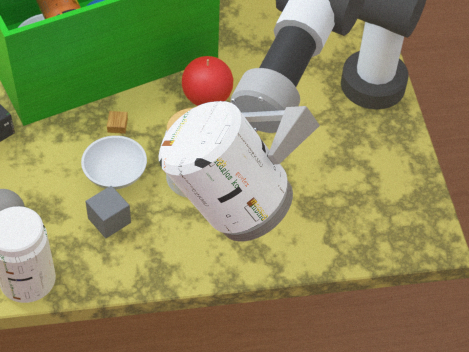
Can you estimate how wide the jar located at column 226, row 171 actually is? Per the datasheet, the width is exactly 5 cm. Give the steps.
Physical size = 5.0 cm (given)
Answer: 5.0 cm
